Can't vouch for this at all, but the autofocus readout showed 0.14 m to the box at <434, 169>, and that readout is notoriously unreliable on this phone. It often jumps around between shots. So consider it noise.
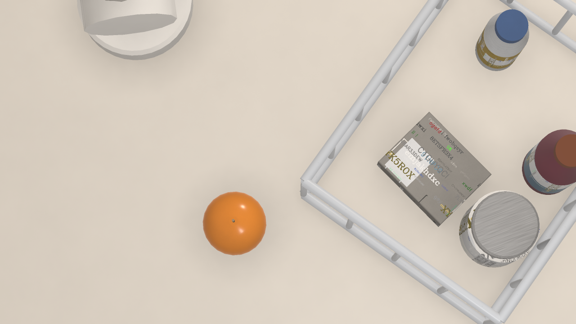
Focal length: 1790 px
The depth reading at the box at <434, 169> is 1.75 m.
